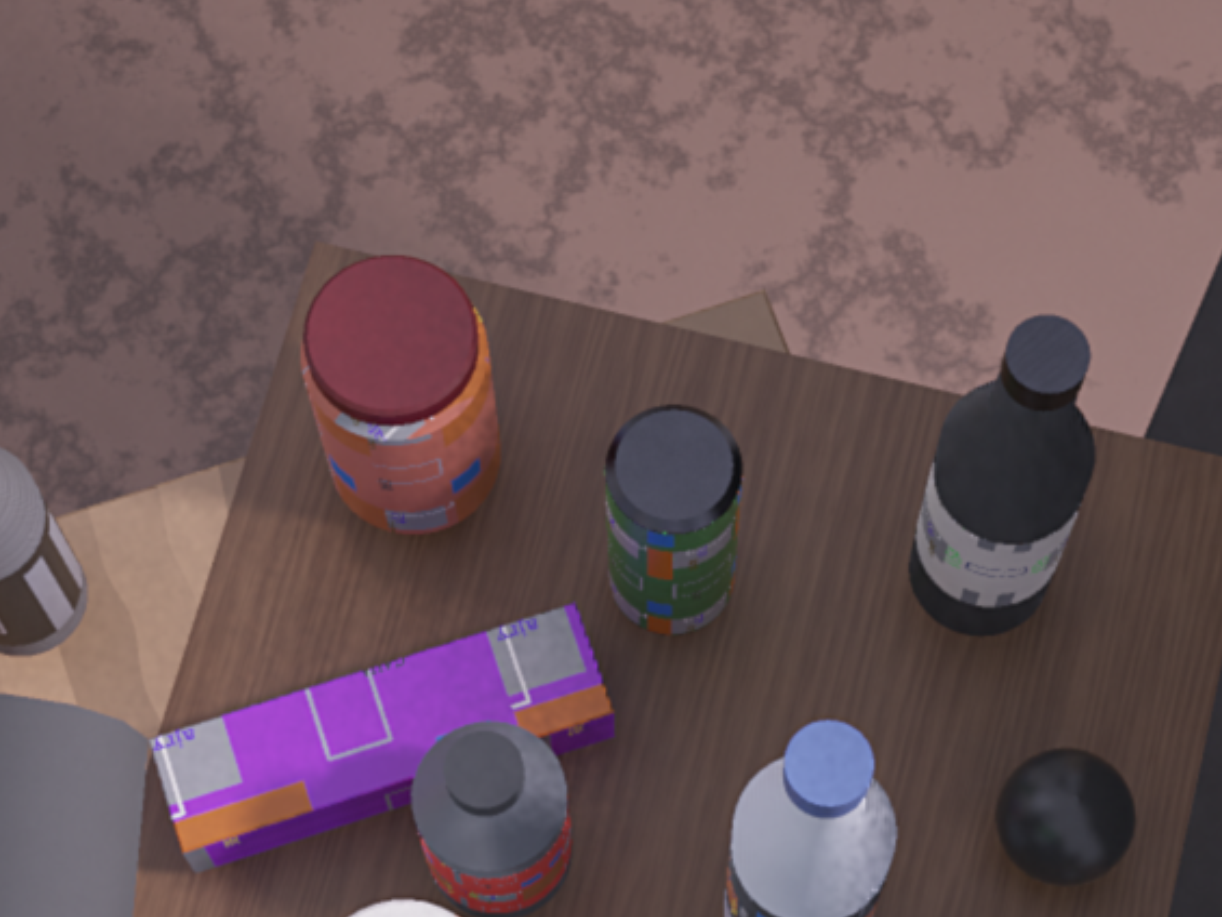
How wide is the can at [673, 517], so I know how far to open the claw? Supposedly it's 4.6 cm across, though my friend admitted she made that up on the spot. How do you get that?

Depth ≈ 114.1 cm
Opposite edges: (608, 520), (738, 520)
Apparent span = 738 - 608 = 130 px
Focal length ≈ 2970 px
True span = depth · apparent span / focal length = 114.1 · 130 / 2970 = 5.0 cm
